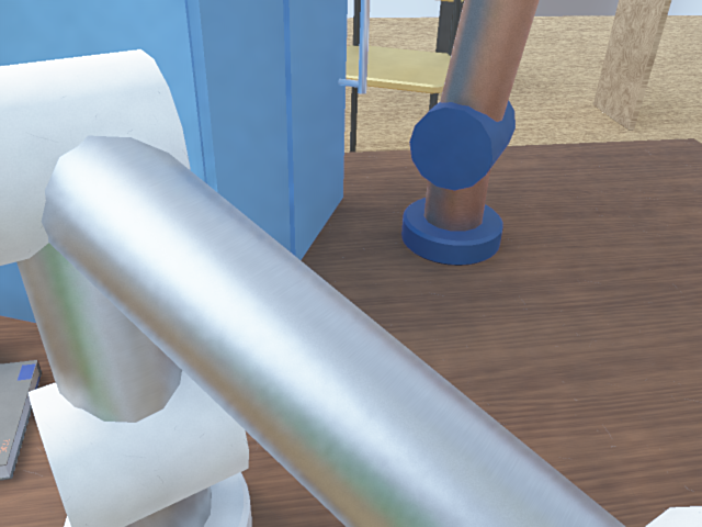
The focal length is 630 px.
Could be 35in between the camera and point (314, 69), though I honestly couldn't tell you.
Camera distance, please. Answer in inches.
Approximately 27in
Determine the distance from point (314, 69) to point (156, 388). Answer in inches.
Approximately 17in
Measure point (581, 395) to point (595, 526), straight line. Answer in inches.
Approximately 15in
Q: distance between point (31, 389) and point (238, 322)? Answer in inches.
Approximately 16in
